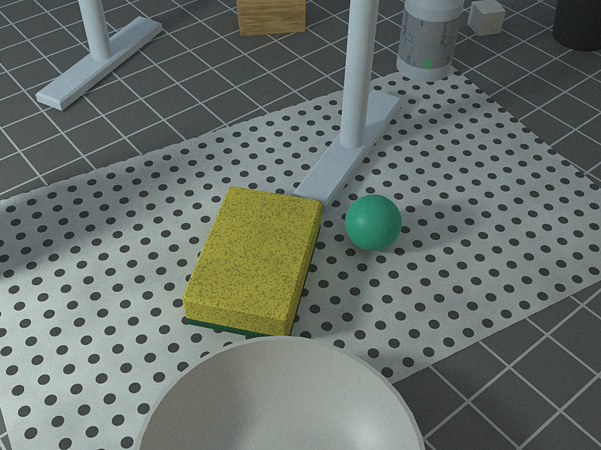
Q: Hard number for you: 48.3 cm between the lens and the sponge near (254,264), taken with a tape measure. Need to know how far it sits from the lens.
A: 48.3 cm
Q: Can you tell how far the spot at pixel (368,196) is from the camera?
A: 51.7 cm
